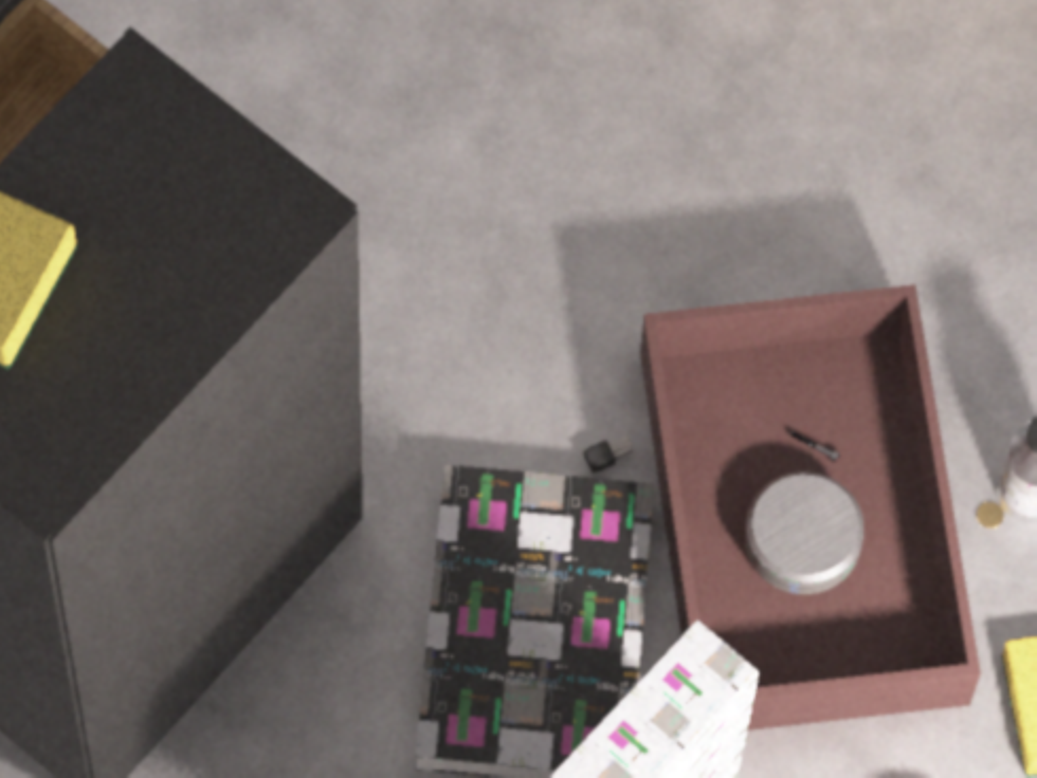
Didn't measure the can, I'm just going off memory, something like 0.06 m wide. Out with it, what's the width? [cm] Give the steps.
Depth ≈ 386.3 cm
Edge pixels: (746, 532), (862, 532)
Size in the image = 862 − 746 = 116 px
Focal length ≈ 5340 px
Actual size = depth × size in the image / focal length = 386.3 × 116 / 5340 = 8.4 cm
